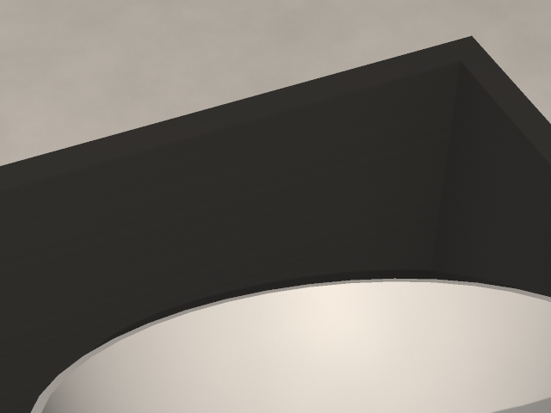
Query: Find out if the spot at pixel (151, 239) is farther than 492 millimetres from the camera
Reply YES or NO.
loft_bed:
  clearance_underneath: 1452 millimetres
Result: NO
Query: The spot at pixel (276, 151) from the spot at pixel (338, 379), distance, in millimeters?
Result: 81 millimetres
